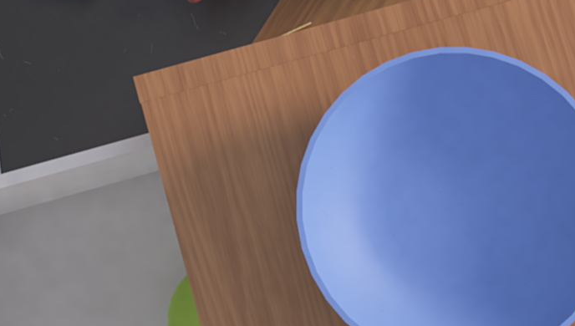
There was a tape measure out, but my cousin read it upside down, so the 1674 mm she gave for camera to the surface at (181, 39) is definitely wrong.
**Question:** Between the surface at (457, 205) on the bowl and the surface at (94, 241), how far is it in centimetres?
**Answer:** 28.3

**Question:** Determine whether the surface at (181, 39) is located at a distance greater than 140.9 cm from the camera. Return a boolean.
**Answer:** False

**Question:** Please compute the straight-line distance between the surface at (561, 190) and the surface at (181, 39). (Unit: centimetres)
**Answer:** 62

